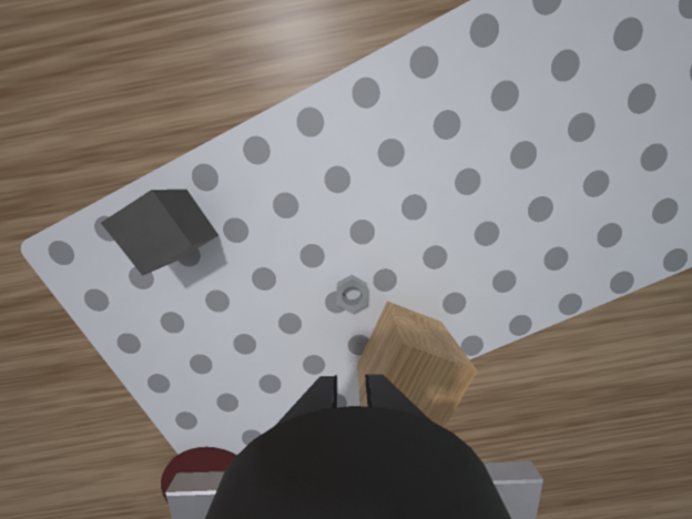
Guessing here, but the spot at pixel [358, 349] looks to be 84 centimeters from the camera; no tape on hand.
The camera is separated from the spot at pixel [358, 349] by 26 centimeters.
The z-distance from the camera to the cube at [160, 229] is 19 centimeters.
